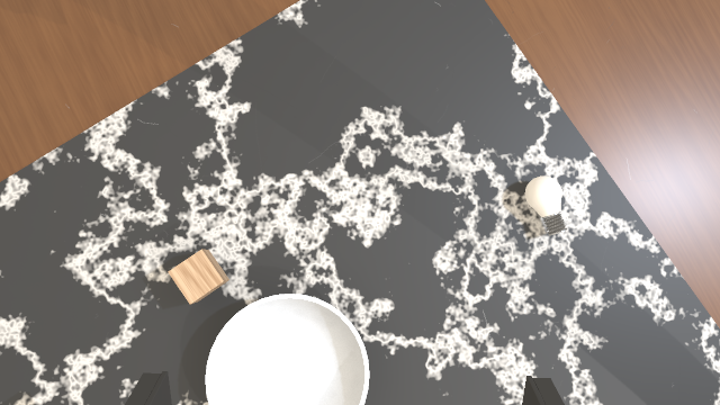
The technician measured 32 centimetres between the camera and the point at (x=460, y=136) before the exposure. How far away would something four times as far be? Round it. 128 centimetres.
